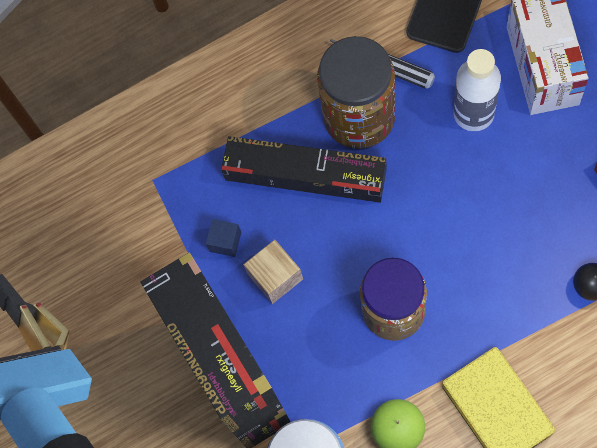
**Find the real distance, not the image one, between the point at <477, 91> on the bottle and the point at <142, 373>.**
0.5 meters

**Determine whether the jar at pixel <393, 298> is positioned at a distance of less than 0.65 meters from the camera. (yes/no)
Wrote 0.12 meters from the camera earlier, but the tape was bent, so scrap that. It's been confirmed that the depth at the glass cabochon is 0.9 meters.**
No

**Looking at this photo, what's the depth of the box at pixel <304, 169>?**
1.43 meters

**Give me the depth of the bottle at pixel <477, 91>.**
1.37 meters

